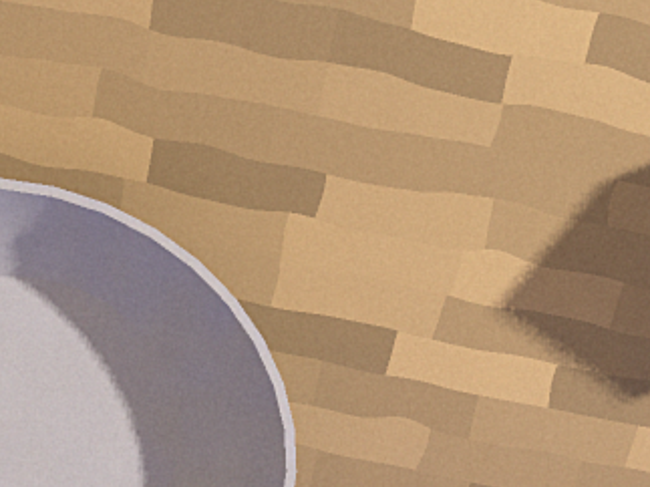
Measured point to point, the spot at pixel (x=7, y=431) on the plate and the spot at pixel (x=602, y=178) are 201 mm apart.
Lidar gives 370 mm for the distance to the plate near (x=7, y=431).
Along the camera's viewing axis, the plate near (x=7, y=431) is 370 mm out.
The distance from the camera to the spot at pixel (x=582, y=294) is 349 mm.
